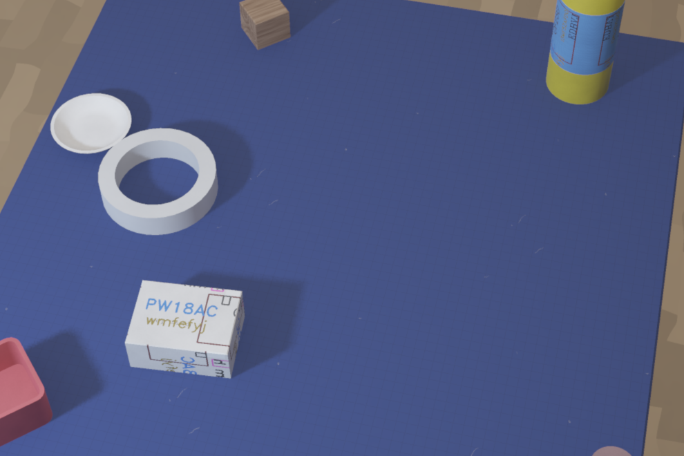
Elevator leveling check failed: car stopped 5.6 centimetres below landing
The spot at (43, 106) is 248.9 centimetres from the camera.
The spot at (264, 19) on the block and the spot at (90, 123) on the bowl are 19.6 centimetres apart.
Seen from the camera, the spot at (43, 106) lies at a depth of 248.9 centimetres.
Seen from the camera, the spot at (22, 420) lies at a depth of 111.7 centimetres.
